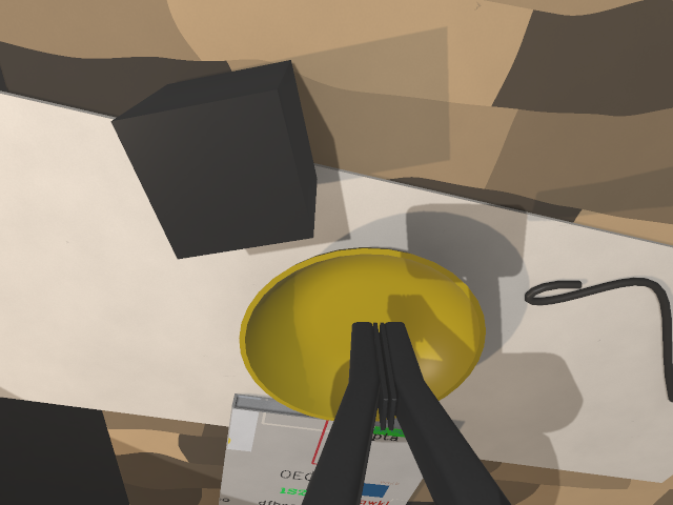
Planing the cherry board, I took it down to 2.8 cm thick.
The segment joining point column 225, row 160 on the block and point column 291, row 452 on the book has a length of 24.3 cm.
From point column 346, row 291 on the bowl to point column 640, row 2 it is 17.5 cm.
